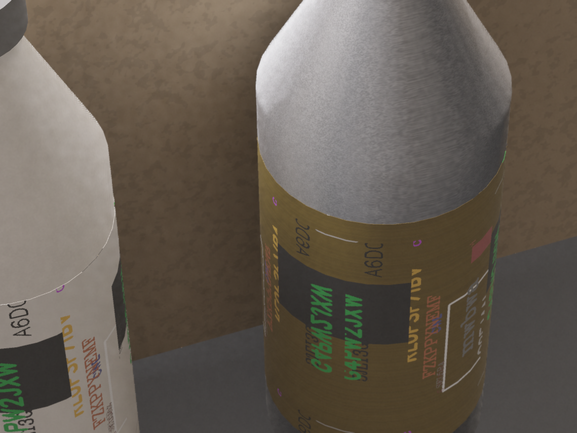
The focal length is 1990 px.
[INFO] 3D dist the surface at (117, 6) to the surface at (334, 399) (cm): 12.9
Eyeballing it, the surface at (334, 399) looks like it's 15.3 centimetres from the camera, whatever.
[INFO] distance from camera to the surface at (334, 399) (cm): 56.5
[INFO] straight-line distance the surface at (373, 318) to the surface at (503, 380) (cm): 9.6
